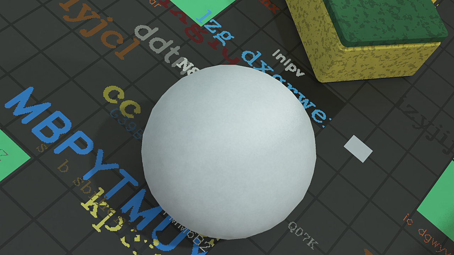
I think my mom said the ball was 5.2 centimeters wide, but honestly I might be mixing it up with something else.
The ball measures 6.4 centimeters across.
